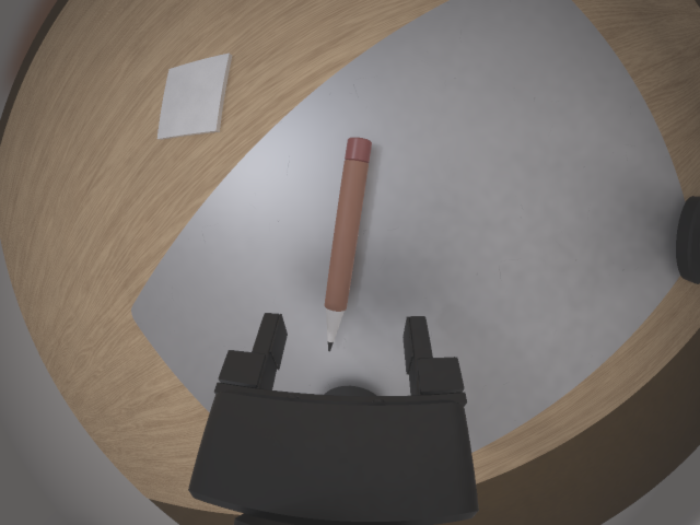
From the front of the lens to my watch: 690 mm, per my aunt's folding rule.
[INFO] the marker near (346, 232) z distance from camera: 169 mm
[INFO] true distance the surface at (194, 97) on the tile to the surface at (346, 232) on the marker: 168 mm
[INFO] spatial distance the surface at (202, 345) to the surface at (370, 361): 153 mm
